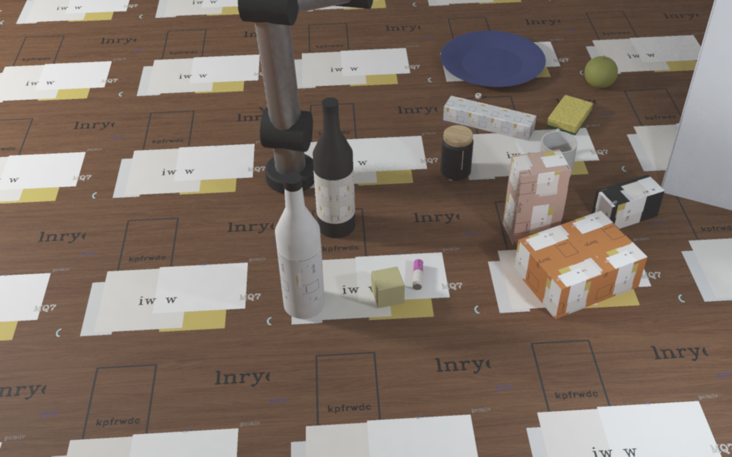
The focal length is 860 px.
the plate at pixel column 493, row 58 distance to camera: 2.2 m
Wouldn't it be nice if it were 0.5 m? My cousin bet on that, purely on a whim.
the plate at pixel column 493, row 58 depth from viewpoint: 2.2 m
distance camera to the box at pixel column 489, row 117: 1.9 m
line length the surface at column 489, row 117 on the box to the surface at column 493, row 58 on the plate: 0.3 m
